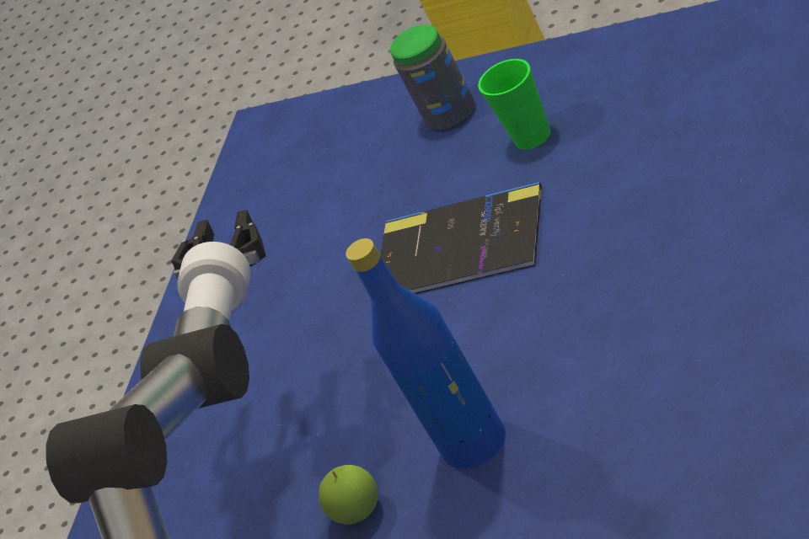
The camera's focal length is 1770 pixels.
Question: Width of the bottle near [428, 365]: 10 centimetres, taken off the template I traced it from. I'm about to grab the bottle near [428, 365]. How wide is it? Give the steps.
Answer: True size = 10.0 cm (your figure)
Answer: 10.0 cm
